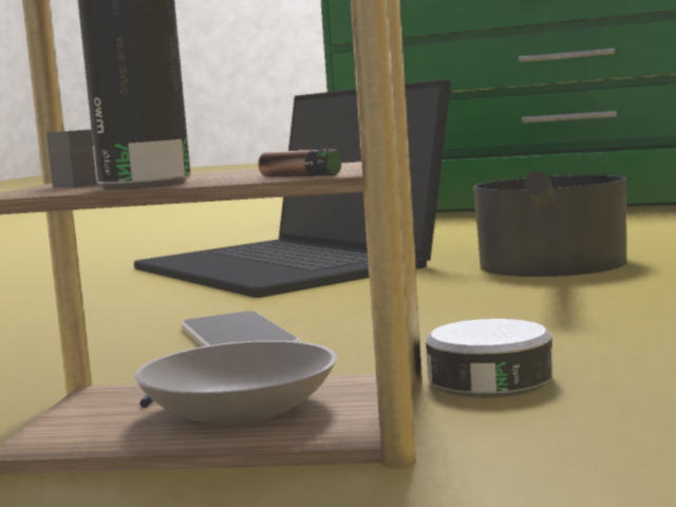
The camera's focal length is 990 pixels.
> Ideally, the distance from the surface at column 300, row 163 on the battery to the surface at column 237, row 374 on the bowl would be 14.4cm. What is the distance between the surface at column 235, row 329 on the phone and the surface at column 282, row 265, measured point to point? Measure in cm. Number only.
33.3
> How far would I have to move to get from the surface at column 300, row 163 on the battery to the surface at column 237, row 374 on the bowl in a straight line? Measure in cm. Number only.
18.7
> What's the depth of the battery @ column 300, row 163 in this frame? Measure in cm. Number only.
53.9
